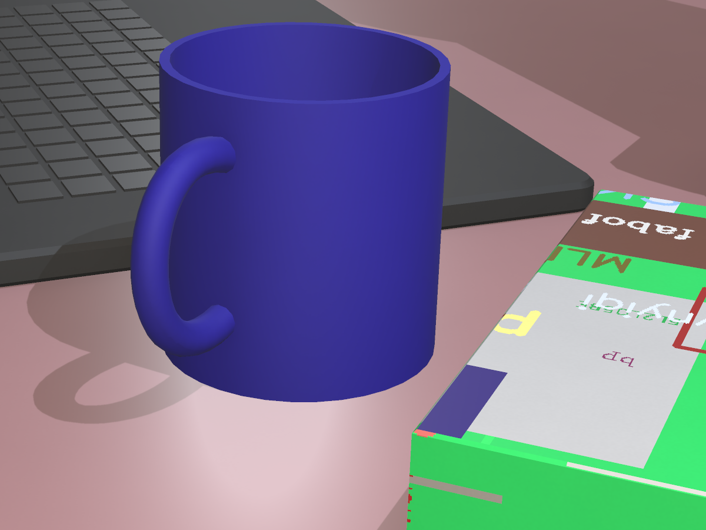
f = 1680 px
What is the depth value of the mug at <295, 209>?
45.7 centimetres

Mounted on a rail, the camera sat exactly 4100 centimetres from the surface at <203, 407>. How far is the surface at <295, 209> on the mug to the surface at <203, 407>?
6.4 centimetres

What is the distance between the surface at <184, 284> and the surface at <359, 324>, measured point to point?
5.2 centimetres

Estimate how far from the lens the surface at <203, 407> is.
4100 centimetres can't be right. It looks like about 47.5 centimetres.

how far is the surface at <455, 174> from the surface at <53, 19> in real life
26.9 centimetres

